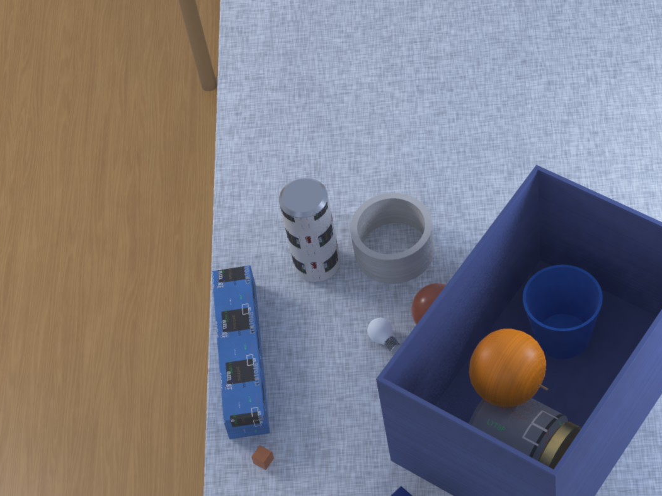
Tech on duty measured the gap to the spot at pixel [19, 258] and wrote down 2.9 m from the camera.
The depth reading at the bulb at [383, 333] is 1.89 m.
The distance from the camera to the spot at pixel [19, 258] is 2.9 m.
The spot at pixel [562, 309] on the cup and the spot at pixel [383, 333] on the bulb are 0.2 m apart.
